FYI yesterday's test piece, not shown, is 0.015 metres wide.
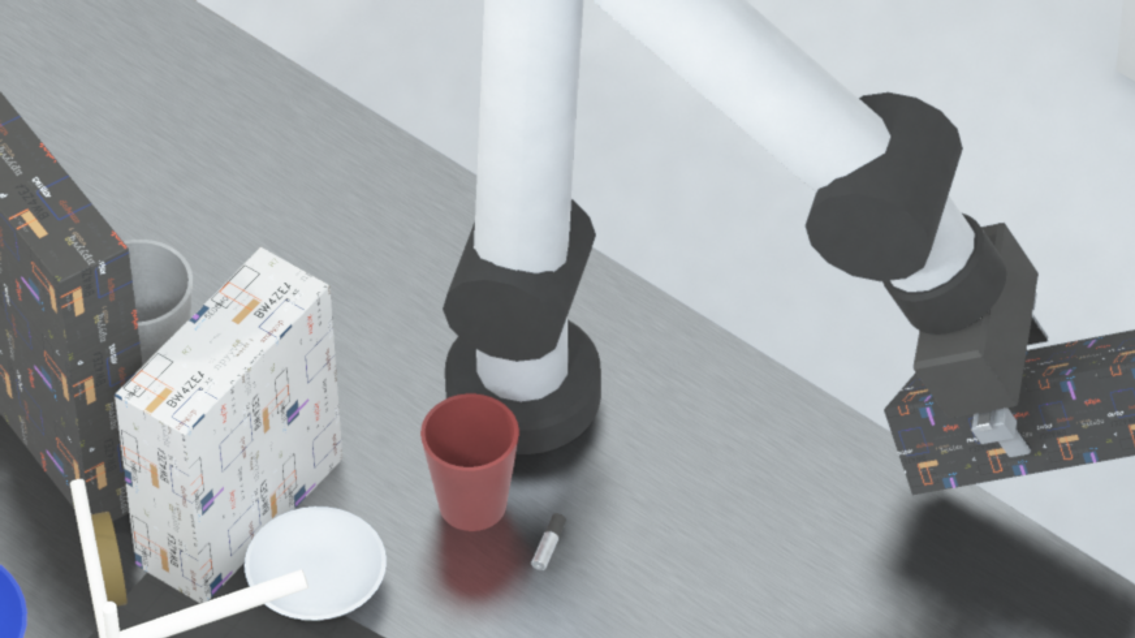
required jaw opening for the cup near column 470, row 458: 0.06 metres
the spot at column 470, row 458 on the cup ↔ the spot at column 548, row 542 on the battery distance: 0.08 metres
